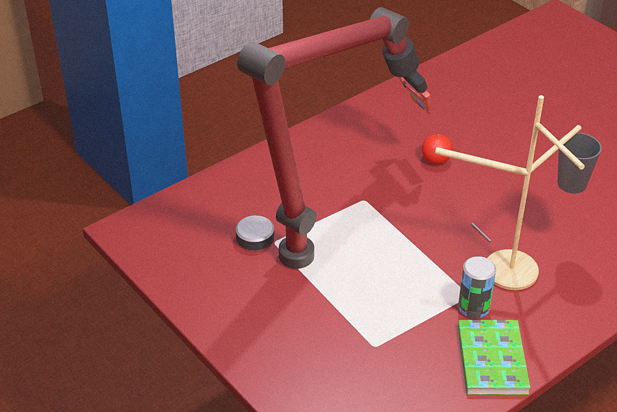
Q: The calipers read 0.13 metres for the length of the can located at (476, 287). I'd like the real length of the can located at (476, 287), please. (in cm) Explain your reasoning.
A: Physical size ~ 13.0 cm (from the question)
No estimate is needed, so the answer is 13.0 cm.
